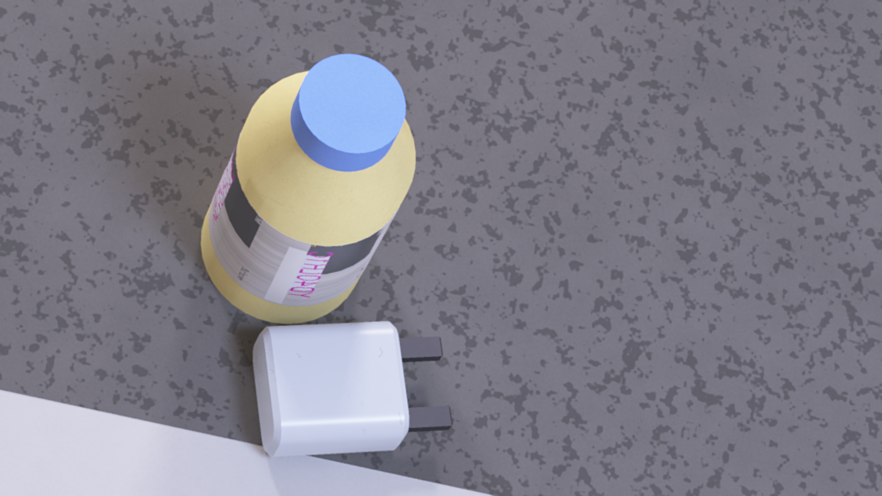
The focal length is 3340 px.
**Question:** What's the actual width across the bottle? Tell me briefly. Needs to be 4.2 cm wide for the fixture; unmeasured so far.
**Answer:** Measured across, the bottle comes to 4.9 cm.

